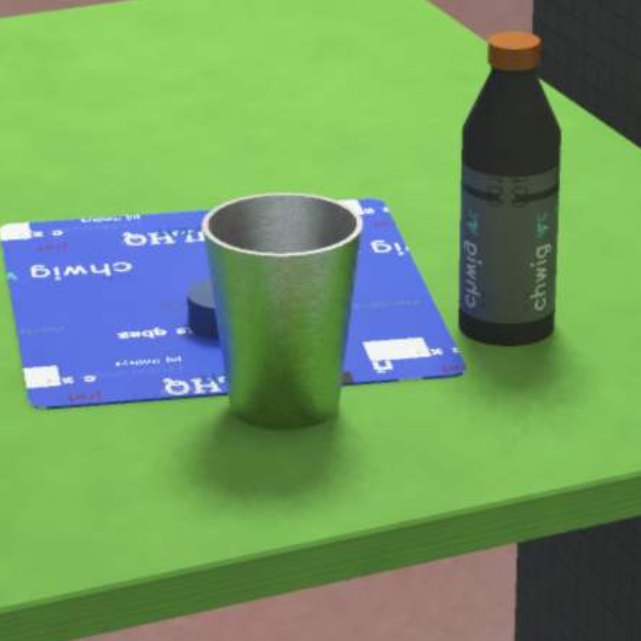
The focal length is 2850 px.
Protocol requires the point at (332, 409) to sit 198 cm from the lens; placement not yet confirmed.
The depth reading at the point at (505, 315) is 169 cm.
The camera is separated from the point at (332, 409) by 160 cm.
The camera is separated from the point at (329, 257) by 154 cm.
